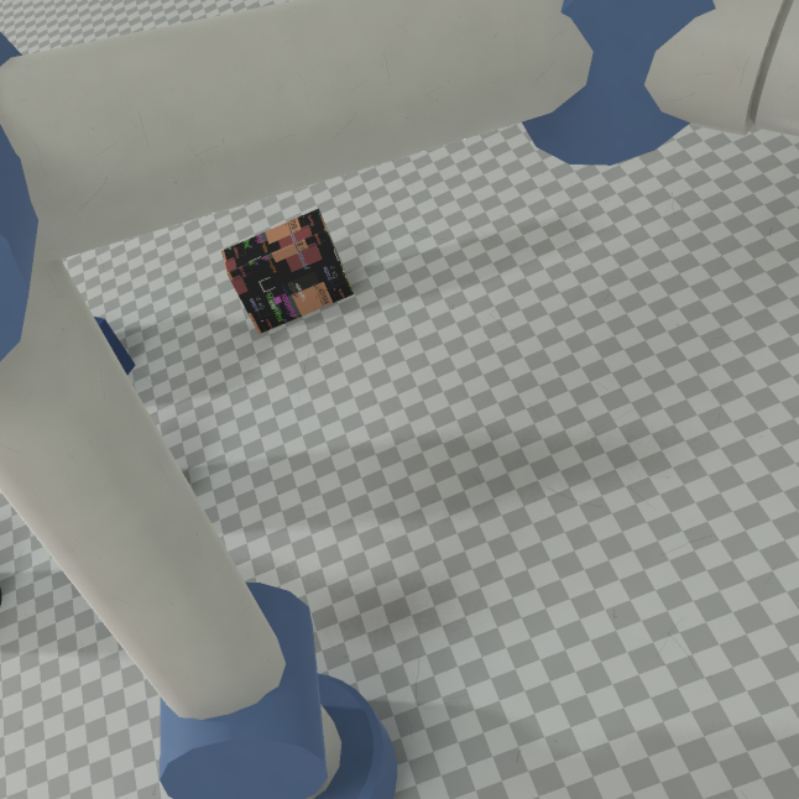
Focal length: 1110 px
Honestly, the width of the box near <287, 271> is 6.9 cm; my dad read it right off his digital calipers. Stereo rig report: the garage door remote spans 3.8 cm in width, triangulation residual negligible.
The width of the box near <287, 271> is 6.9 cm.
